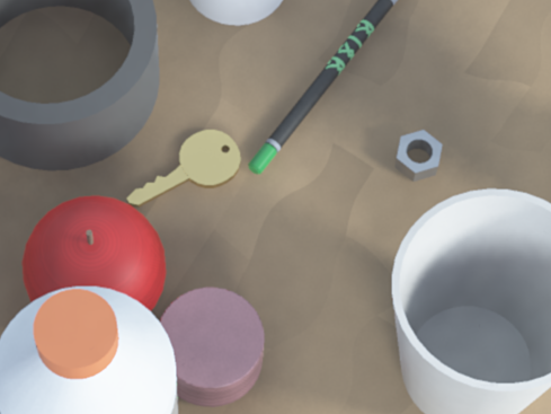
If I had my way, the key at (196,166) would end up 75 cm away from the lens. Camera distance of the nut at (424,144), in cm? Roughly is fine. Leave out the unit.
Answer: 87
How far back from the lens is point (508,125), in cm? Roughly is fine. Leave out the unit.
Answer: 88
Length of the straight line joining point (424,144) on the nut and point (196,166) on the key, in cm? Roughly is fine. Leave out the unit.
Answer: 11
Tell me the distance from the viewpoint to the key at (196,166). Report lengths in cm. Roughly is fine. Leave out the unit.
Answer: 86
